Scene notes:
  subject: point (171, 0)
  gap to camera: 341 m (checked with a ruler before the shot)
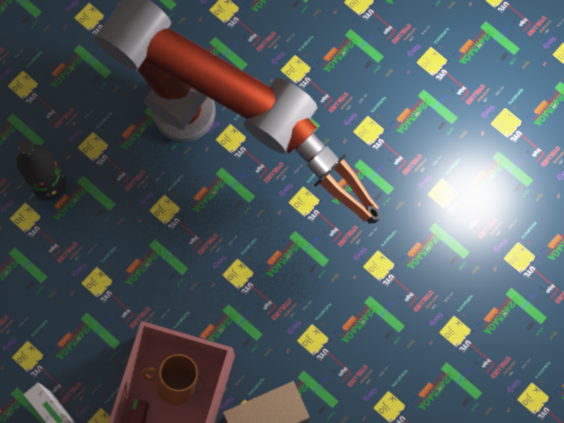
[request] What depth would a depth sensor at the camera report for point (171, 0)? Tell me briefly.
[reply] Roughly 341 centimeters. The 341 m figure must have the wrong number or unit.
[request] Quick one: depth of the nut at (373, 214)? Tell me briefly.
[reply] Estimated at 311 centimeters.
